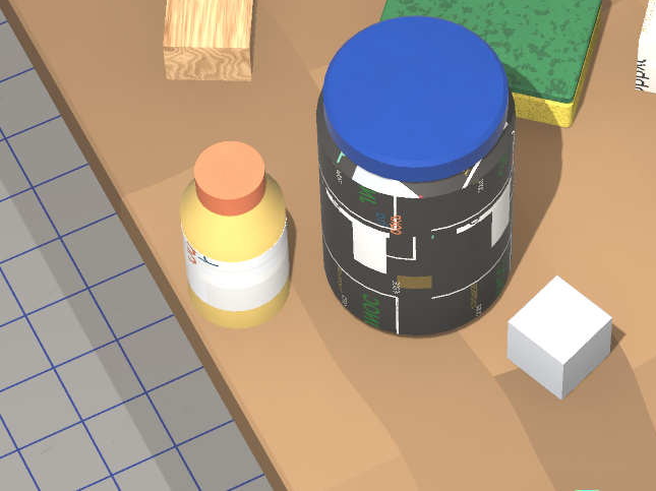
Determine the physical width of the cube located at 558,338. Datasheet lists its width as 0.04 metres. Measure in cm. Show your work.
True size ≈ 4.0 cm, as given
Answer: 4.0 cm
